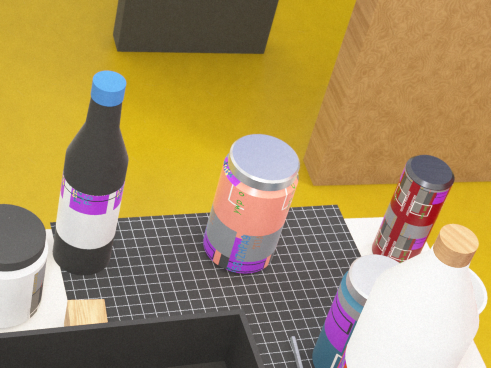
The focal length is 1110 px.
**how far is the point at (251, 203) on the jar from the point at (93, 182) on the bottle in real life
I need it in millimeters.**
162 millimetres

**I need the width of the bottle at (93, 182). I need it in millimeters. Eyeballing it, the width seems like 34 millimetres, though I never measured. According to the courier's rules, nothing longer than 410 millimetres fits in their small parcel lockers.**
59 millimetres

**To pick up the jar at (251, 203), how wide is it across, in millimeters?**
76 millimetres

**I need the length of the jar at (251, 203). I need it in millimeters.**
150 millimetres

